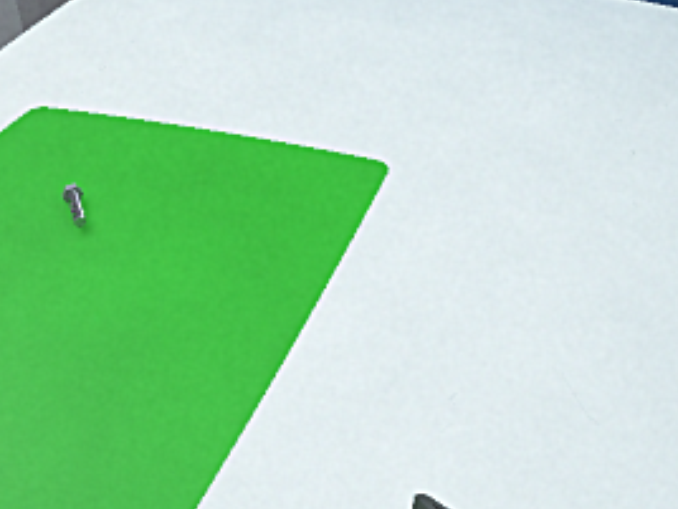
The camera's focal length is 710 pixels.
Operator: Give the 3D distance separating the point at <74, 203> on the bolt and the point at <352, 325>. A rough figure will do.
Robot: 15 cm.
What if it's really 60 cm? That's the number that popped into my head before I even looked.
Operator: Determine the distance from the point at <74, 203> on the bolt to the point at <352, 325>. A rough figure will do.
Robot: 15 cm.
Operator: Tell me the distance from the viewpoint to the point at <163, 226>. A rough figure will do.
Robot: 33 cm.
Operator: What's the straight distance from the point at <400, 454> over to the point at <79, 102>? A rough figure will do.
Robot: 32 cm.
